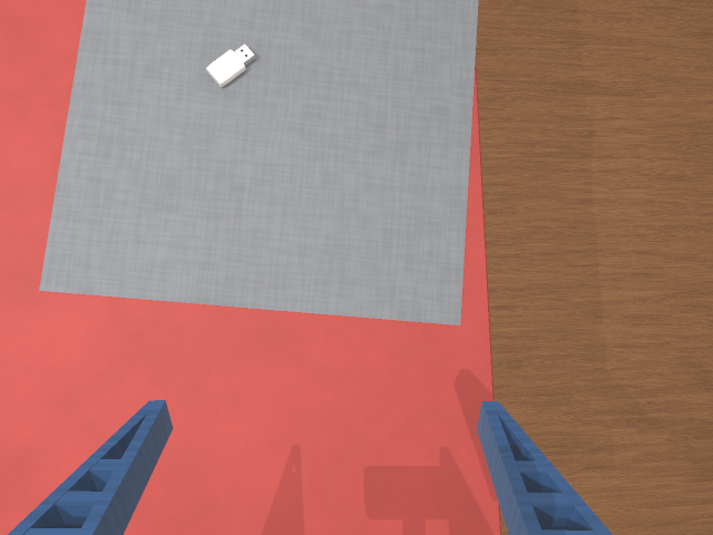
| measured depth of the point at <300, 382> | 13 in |
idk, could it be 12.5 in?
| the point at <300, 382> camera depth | 13 in |
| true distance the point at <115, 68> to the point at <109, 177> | 3.5 in |
